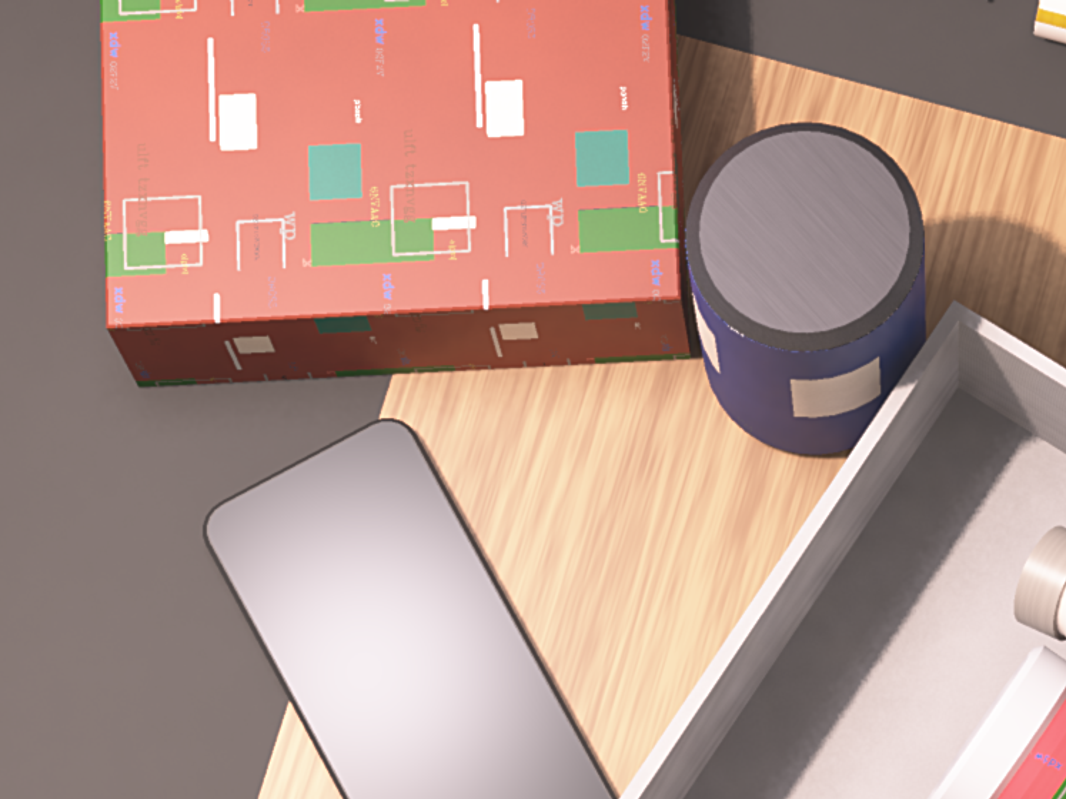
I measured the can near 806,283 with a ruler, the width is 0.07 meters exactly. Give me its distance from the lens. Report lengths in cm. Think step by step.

Real span = 7.0 cm, as given
Edge pixels: (695, 302), (923, 274)
Span in pixels = sqrt((923 - 695)^2 + (302 - 274)^2) = 230 px
Focal length ≈ 5510 px
Distance from the camera = focal length * real span / span in pixels = 5510 * 7.0 / 230 = 167.7 cm
